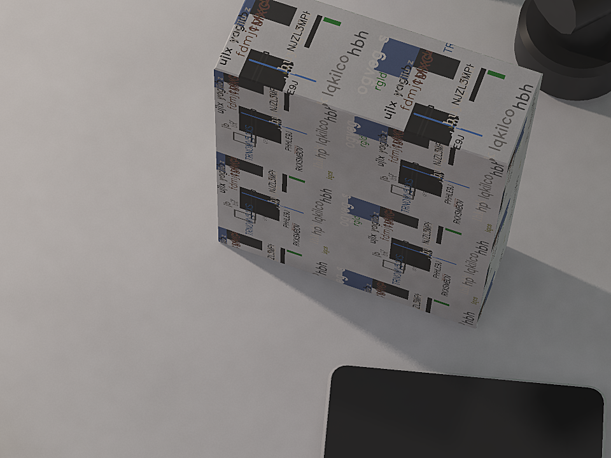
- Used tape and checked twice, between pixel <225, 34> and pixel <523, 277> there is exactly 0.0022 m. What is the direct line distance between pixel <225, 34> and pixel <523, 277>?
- That 0.0022 m doesn't fit this picture. I'd estimate 0.24 m.
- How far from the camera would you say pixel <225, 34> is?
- 1.47 m from the camera.
